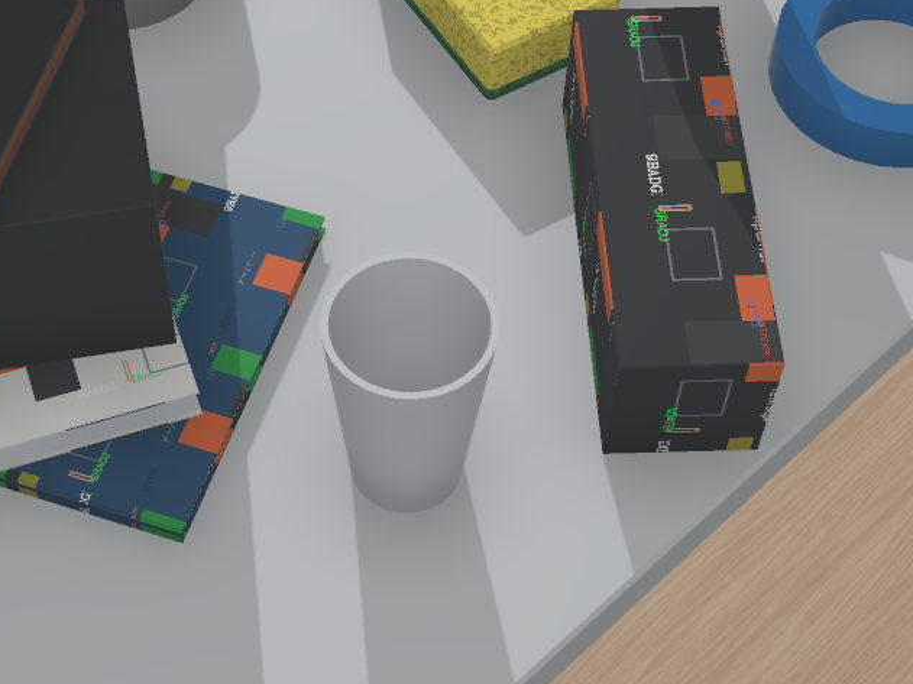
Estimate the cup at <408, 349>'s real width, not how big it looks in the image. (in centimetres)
~6.2 cm

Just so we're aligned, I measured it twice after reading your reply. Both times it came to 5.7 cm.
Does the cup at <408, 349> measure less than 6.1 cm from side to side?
yes

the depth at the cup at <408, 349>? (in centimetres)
~69.5 cm

